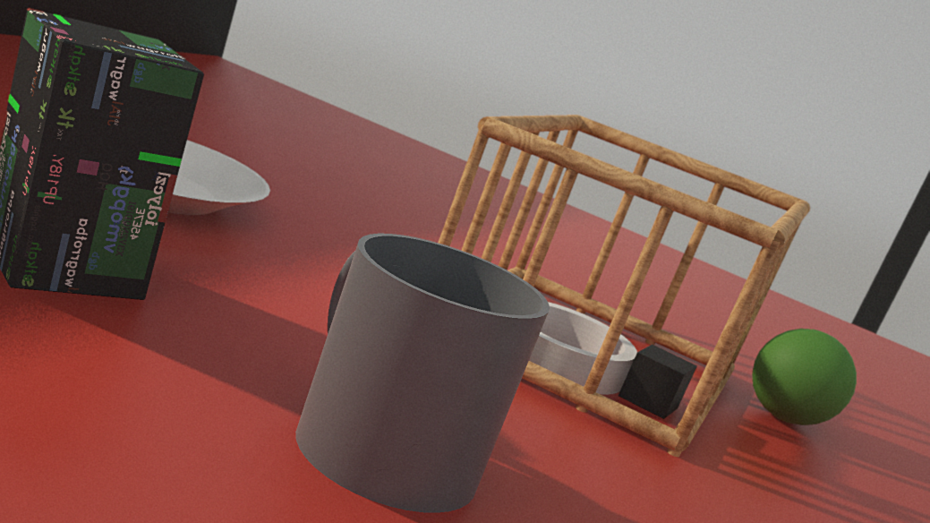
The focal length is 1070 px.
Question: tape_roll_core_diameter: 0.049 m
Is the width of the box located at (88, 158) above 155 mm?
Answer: No

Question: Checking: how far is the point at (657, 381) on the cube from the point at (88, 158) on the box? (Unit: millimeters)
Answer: 369

